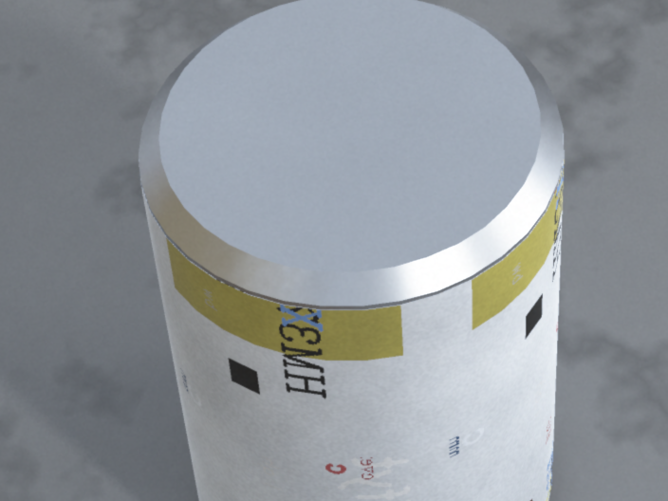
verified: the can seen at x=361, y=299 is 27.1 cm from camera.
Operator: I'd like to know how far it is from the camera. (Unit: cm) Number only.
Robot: 27.1
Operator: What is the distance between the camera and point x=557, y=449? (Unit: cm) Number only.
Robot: 35.2
